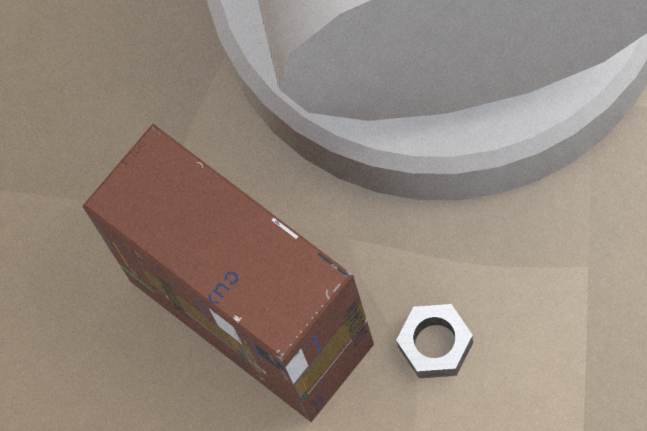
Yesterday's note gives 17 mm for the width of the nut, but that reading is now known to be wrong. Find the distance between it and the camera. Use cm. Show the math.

Real size ≈ 2.2 cm
Edge pixels: (397, 343), (472, 338)
Apparent size = √((472 − 397)² + (343 − 338)²) = 75 px
Focal length ≈ 2520 px
Distance from the camera = focal length × real size ÷ apparent size = 2520 × 2.2 ÷ 75 = 73.9 cm
